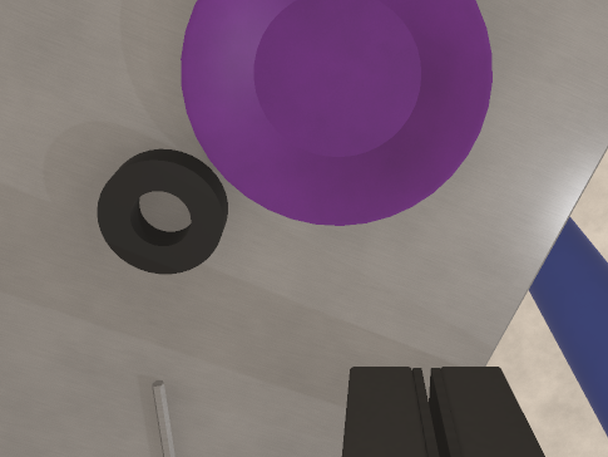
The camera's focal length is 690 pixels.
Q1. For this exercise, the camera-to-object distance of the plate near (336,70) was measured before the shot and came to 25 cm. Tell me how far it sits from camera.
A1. 25 cm

